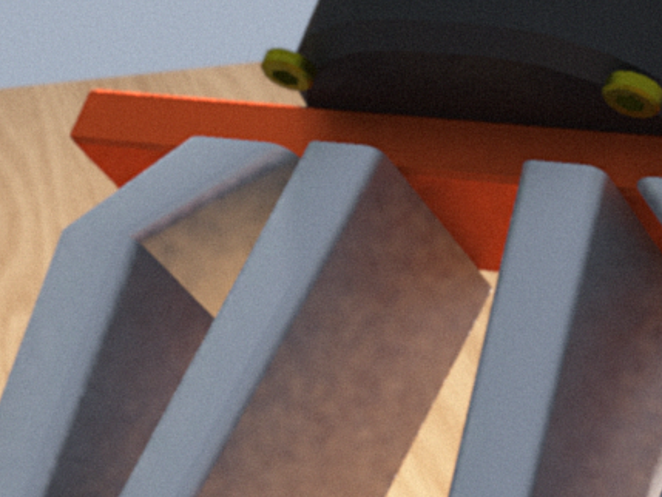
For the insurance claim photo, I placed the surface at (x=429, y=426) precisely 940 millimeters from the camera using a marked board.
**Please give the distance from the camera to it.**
940 millimeters

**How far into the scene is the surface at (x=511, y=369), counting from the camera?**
172 millimeters

